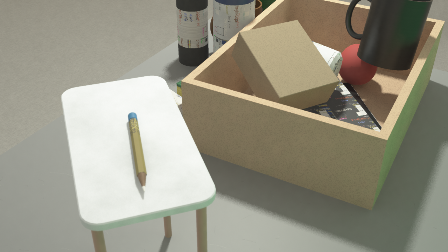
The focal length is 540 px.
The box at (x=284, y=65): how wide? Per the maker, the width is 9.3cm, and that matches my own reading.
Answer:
9.3cm.
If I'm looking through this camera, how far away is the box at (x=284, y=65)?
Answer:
~62.2cm.
